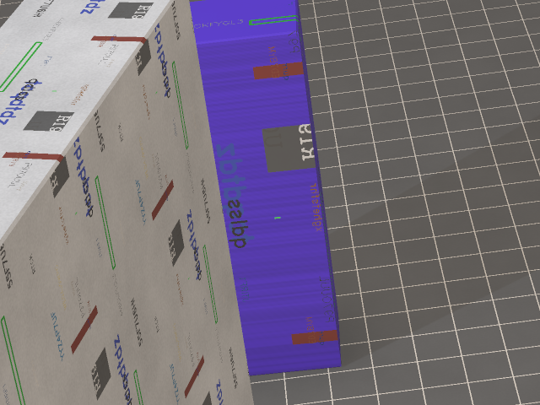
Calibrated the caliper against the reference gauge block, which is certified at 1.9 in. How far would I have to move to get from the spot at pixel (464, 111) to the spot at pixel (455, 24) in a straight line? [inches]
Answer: My estimate is 4.2 in.
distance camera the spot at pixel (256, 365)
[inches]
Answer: Roughly 34.7 in.
